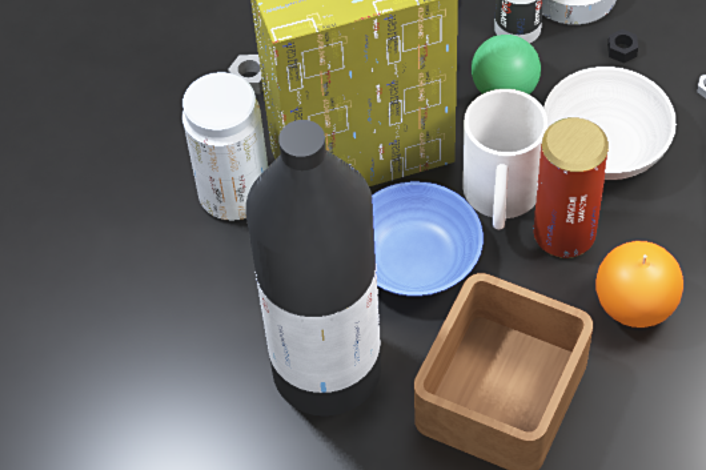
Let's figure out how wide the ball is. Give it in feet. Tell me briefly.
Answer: Looks like 0.2 ft.
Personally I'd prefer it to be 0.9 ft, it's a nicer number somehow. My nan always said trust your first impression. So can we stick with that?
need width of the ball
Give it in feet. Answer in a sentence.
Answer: My estimate is 0.2 ft.
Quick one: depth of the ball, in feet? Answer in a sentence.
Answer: I'd say 4.7 ft.
